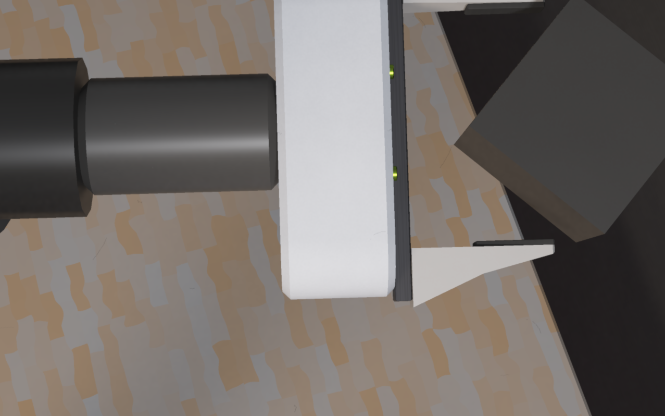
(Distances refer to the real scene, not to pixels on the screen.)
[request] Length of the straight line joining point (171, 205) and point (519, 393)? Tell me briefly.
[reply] 229 millimetres
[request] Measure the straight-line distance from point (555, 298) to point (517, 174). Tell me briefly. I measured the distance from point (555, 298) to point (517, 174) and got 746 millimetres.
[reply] It's 746 millimetres.
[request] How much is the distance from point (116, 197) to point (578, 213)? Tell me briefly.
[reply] 494 millimetres
